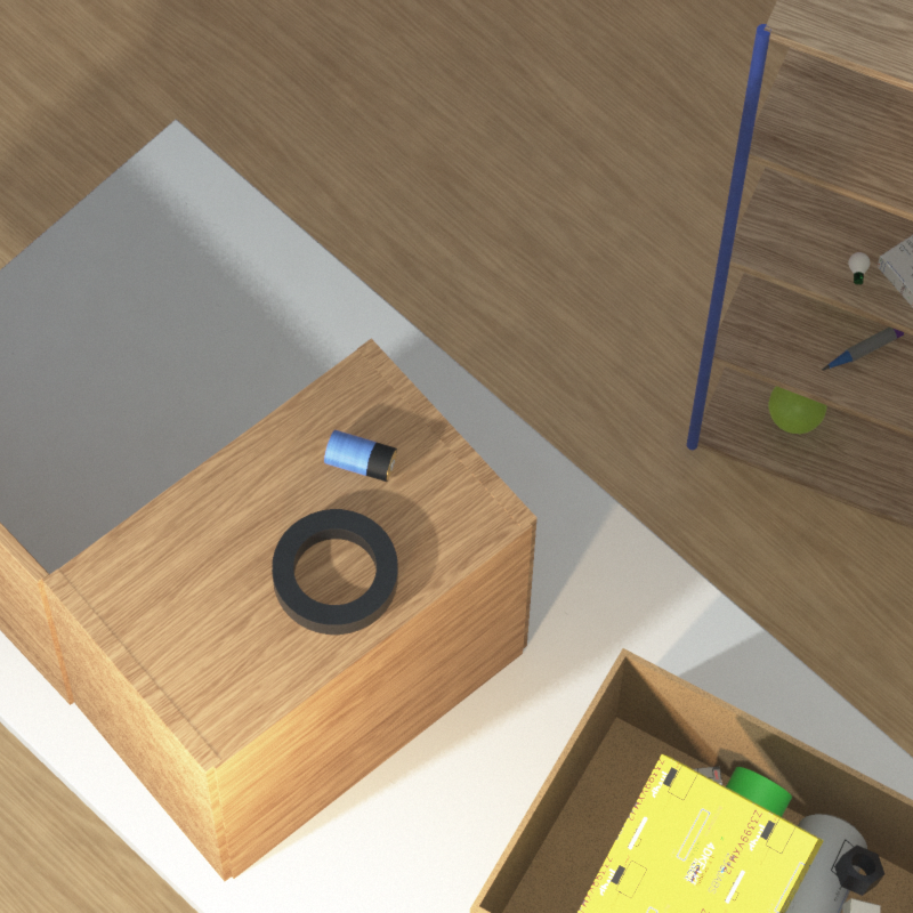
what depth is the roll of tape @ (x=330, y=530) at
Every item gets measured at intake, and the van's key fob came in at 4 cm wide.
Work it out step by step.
Actual size ≈ 11.5 cm
Edge pixels: (272, 571), (397, 571)
Size in the image = 397 − 272 = 125 px
Focal length ≈ 3360 px
Depth = focal length × actual size ÷ size in the image = 3360 × 11.5 ÷ 125 = 309.1 cm
